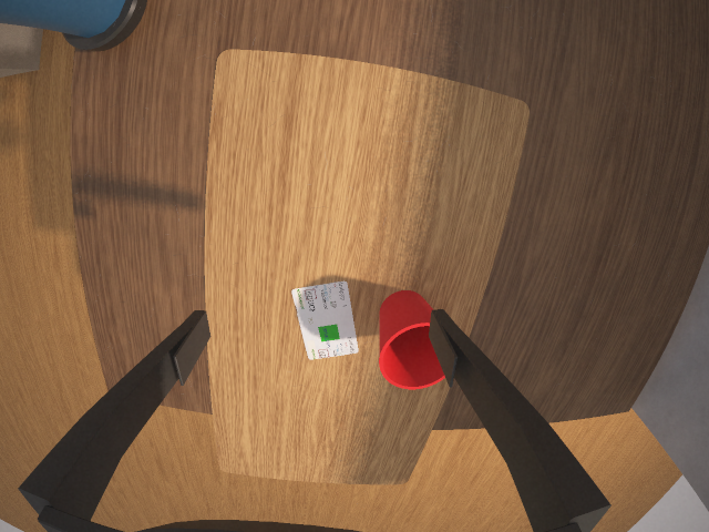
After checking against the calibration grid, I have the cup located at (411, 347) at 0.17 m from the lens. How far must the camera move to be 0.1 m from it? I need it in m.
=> Going by the figure you gave, it's 0.07 m.
